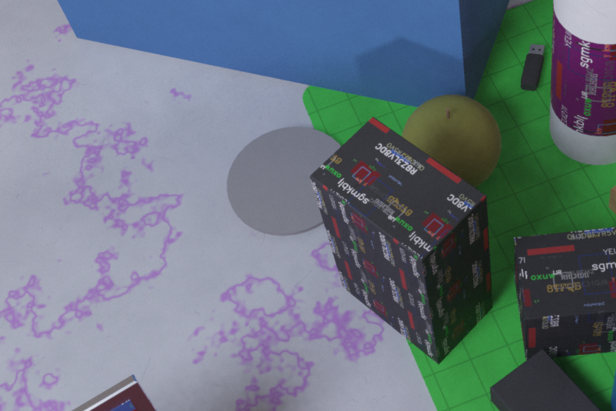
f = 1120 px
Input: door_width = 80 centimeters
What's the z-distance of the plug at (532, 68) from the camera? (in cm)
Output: 93 centimeters
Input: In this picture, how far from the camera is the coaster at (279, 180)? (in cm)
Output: 92 centimeters
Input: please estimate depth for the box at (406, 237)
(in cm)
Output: 69 centimeters
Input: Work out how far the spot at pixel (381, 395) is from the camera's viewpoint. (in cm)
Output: 82 centimeters
